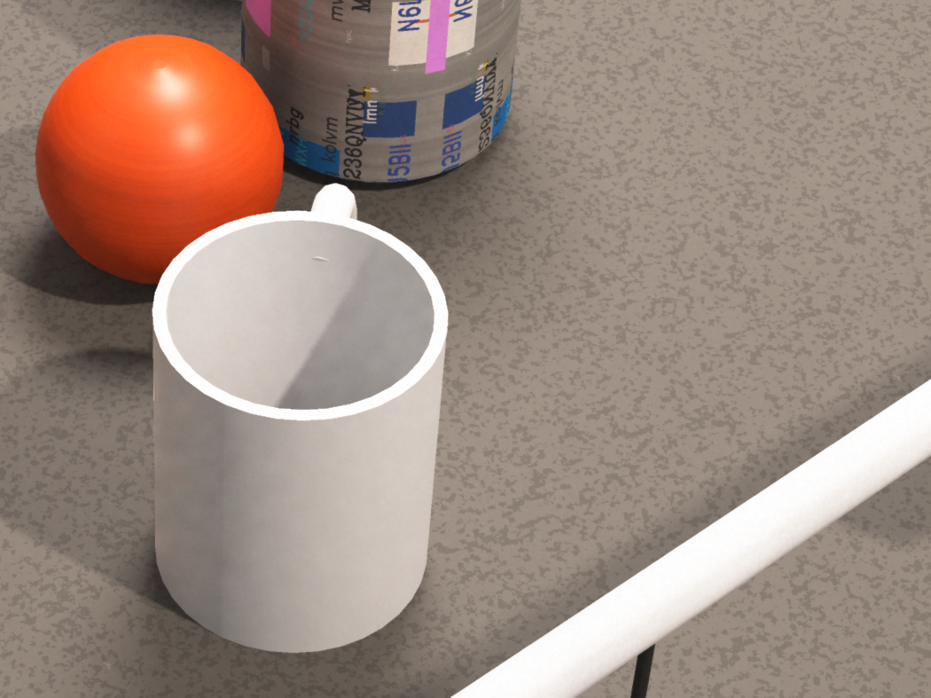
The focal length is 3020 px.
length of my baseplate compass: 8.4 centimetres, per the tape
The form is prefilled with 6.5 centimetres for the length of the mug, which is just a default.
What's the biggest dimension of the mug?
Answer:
My estimate is 10.7 centimetres.
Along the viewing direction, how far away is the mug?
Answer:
Estimated at 69.4 centimetres.
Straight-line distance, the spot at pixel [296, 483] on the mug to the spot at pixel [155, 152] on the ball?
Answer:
roughly 12.3 centimetres
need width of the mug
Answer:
Around 6.7 centimetres, I'd say.
